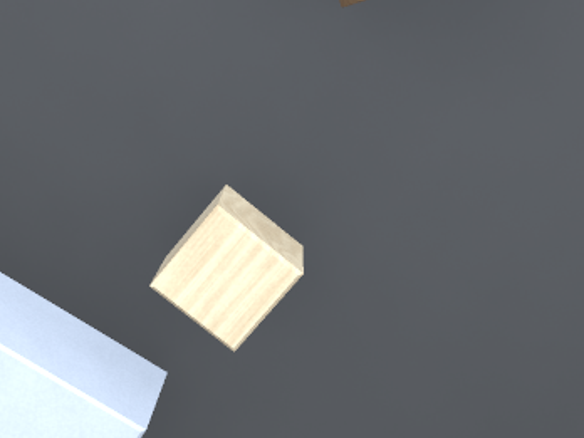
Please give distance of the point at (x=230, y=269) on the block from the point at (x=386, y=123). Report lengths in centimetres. Approximately 5.2 cm
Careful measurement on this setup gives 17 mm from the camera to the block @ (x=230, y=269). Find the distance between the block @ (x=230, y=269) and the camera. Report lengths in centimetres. I think there's been a mix-up: it looks like 16.7 cm, not 17 mm.
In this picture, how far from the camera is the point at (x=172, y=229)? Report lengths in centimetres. Approximately 19 cm
